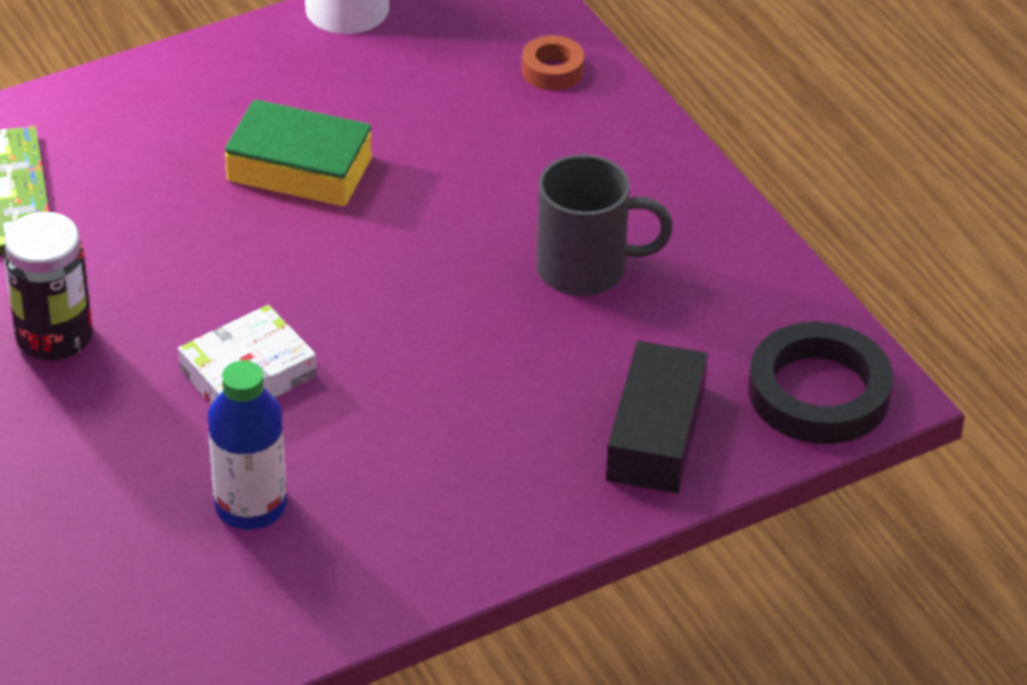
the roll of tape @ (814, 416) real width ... 0.11 meters
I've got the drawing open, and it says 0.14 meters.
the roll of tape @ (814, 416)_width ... 0.14 meters
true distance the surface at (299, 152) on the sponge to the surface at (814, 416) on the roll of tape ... 0.63 meters
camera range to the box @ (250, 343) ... 2.8 meters
